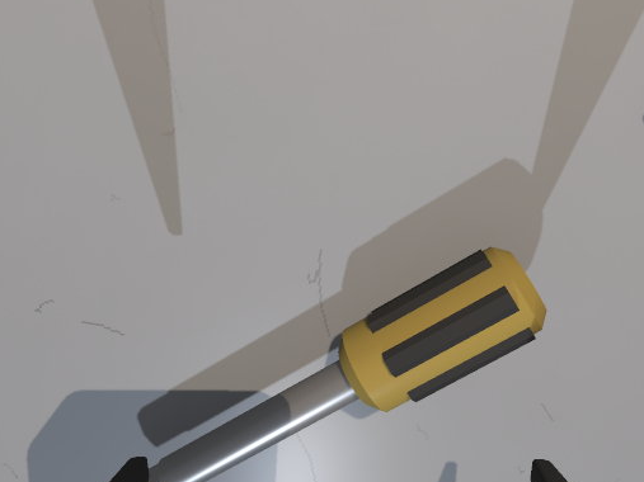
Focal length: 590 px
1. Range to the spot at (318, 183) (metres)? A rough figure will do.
0.13 metres
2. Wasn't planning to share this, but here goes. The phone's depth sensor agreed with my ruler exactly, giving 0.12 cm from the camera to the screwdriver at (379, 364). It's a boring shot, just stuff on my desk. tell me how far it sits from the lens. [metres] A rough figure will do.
About 0.12 metres, going by the photo. Is 0.12 cm a typo?
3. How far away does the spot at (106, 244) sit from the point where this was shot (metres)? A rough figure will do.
0.14 metres
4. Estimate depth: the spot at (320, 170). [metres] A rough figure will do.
0.13 metres
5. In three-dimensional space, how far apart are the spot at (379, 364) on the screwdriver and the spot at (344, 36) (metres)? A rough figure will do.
0.07 metres
